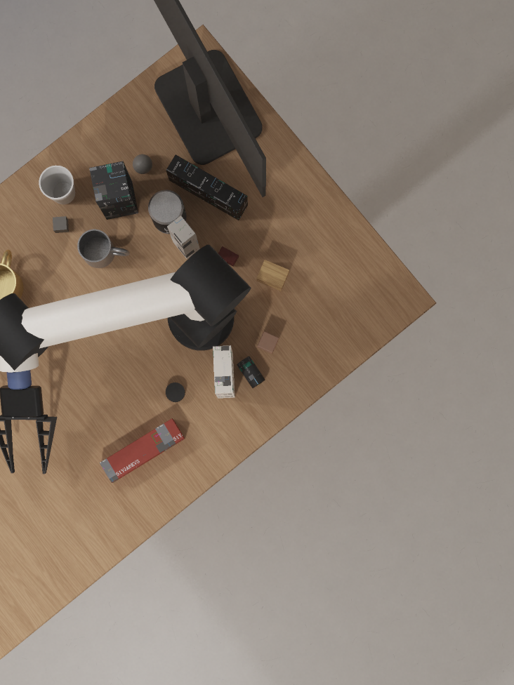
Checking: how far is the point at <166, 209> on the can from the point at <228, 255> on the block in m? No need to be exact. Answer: 0.2 m
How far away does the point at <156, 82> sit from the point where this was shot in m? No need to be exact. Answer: 2.8 m
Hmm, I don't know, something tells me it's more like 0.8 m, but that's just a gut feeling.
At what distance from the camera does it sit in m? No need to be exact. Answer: 2.8 m
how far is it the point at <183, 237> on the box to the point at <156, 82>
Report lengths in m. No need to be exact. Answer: 0.4 m
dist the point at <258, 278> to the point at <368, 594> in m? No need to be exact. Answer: 1.1 m
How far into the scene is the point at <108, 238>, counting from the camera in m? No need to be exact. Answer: 2.7 m
